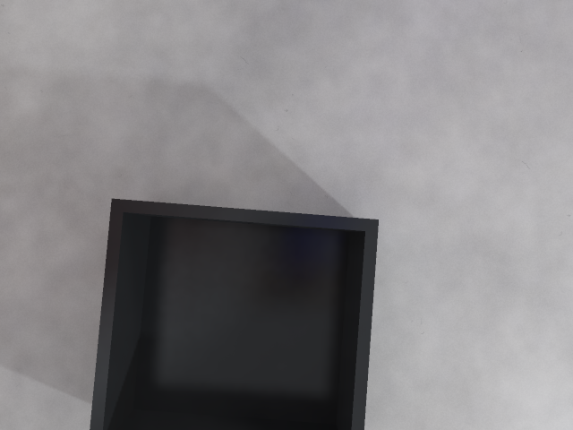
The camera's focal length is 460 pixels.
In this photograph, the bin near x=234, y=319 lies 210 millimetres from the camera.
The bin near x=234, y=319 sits 210 millimetres from the camera.
